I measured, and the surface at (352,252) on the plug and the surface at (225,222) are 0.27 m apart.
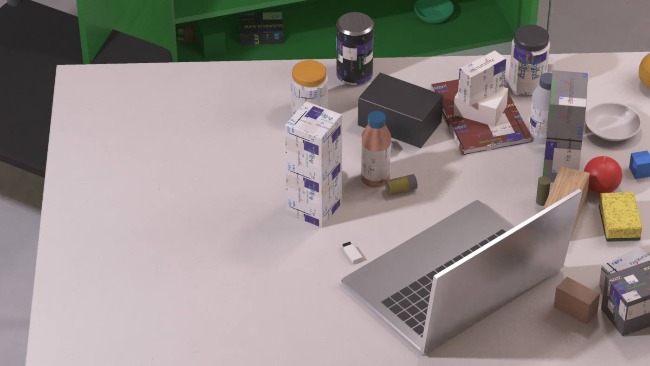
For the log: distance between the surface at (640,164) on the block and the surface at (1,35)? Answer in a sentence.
Measured in 3D, the distance from the surface at (640,164) on the block to the surface at (1,35) is 1.77 m.
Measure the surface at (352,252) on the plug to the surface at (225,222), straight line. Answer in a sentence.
Between the surface at (352,252) on the plug and the surface at (225,222), the distance is 0.27 m.
